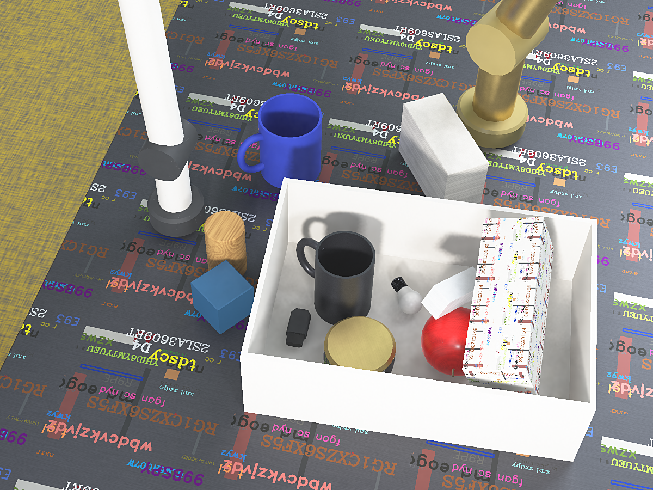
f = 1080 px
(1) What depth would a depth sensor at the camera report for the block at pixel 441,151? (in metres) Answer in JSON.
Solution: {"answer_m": 1.39}
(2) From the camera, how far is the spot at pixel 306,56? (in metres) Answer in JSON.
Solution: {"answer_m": 1.63}
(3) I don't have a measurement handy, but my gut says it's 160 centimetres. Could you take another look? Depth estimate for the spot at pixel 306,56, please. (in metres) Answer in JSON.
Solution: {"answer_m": 1.63}
